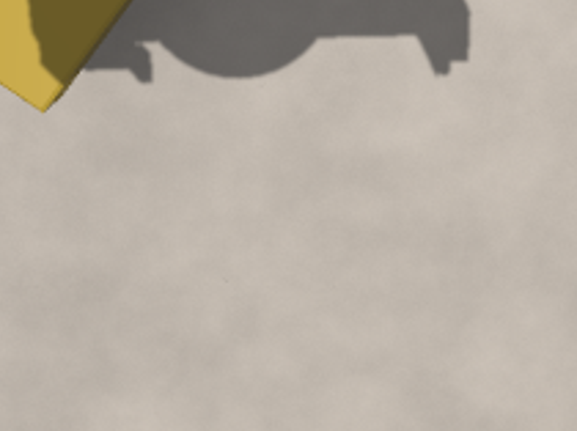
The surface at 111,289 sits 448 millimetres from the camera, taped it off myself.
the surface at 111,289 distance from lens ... 448 millimetres.
